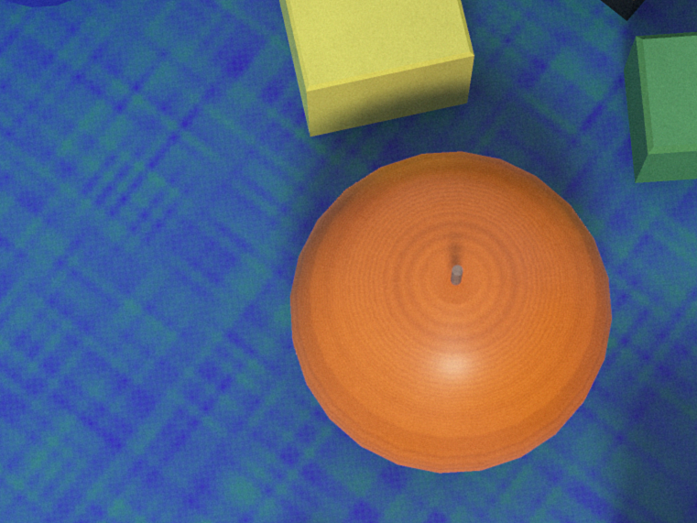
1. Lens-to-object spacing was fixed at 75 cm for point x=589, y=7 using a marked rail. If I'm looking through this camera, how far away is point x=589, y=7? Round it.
75 cm.
